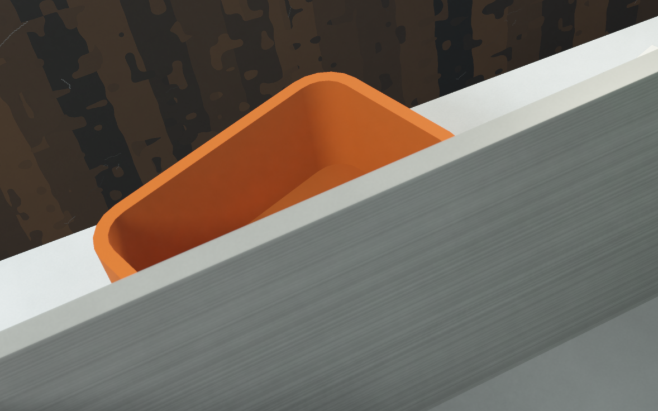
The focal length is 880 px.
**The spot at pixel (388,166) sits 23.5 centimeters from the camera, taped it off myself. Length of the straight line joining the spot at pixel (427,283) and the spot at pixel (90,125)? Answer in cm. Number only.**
41.8

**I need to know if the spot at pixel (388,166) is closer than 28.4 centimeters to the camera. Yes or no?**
Yes

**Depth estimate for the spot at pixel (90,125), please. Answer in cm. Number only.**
62.3

